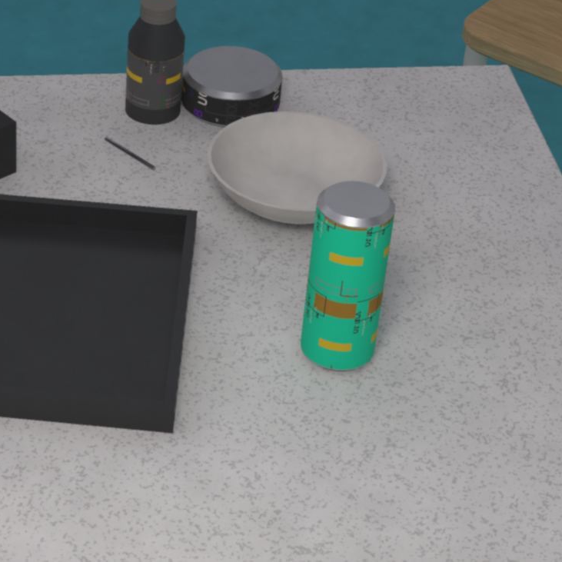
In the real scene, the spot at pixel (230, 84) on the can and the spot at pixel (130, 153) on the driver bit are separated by 0.11 metres, point to point.
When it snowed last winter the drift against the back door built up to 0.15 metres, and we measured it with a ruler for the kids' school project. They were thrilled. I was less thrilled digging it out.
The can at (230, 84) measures 0.08 metres across.
